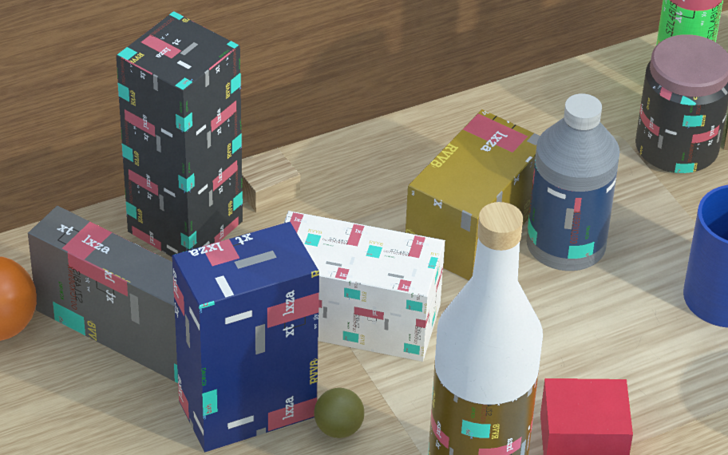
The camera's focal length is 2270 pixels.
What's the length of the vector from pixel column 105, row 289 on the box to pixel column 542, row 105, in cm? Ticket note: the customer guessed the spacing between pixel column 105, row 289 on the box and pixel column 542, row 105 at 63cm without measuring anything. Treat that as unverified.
49cm
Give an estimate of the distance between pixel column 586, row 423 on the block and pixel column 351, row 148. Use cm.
40cm
